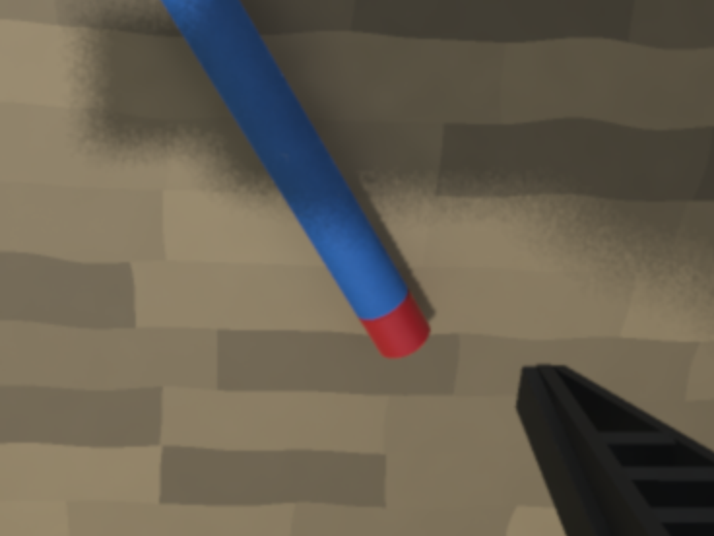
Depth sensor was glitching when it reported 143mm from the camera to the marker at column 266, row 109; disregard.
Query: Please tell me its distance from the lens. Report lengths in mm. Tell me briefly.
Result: About 195mm from the camera.
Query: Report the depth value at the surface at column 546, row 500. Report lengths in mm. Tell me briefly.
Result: Roughly 274mm from the viewpoint.
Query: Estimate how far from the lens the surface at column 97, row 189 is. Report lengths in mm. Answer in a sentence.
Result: The depth is 213mm.
